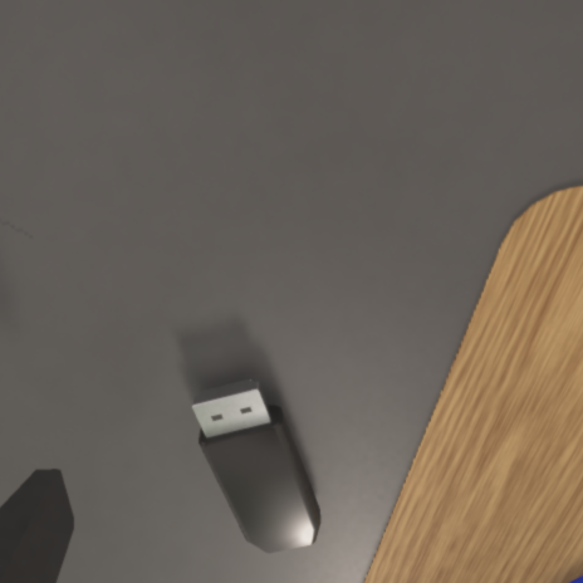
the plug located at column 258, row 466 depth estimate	126mm.
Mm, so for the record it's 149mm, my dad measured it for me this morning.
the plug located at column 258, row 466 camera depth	149mm.
